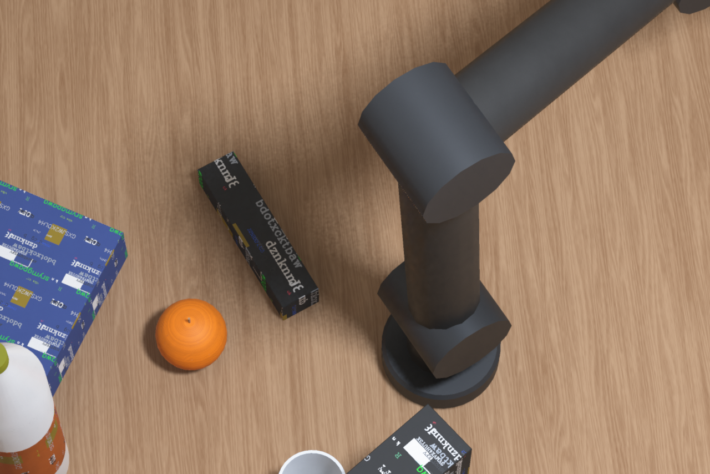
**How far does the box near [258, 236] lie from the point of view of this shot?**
approx. 2.85 metres

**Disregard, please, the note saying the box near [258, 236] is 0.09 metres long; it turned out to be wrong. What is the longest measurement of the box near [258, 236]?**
approx. 0.19 metres

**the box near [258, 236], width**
approx. 0.05 metres

